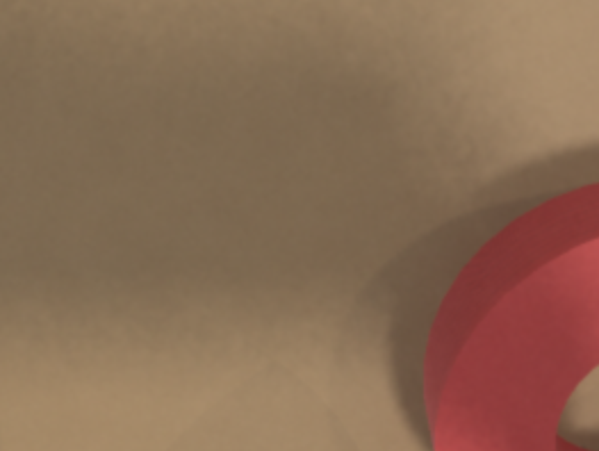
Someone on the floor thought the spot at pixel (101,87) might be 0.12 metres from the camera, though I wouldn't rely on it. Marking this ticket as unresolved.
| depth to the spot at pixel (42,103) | 0.145 metres |
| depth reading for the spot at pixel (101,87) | 0.144 metres |
